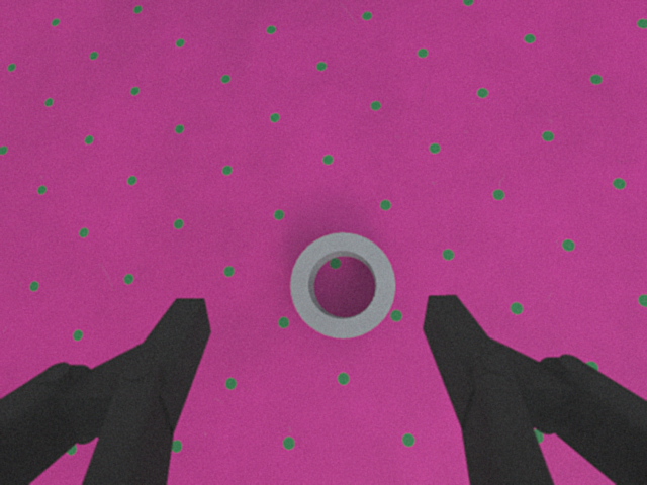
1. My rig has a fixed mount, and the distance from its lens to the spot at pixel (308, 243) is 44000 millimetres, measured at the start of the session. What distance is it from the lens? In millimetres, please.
That 44000 millimetres doesn't fit this picture. I'd estimate 192 millimetres.
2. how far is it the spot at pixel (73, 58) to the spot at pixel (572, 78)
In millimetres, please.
approx. 298 millimetres
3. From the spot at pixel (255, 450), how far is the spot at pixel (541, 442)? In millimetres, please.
approx. 135 millimetres
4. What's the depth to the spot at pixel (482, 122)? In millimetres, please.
approx. 192 millimetres
